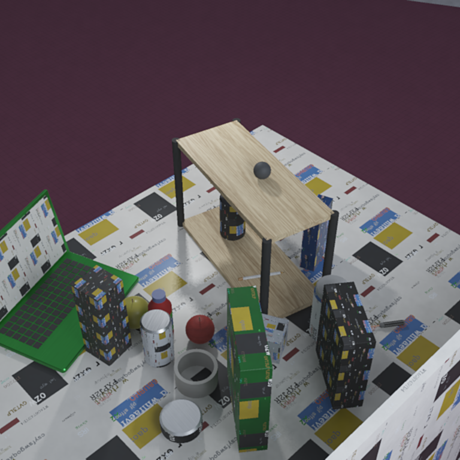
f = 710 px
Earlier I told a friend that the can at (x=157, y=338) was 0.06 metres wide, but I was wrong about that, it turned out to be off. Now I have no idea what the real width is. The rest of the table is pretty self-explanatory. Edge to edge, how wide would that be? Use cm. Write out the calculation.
Distance from the camera ≈ 147.4 cm
Edge pixels: (142, 340), (172, 337)
Size in the image = sqrt((172 - 142)^2 + (340 - 337)^2) = 30 px
True size = distance from the camera * size in the image / focal length = 147.4 * 30 / 710 = 6.2 cm
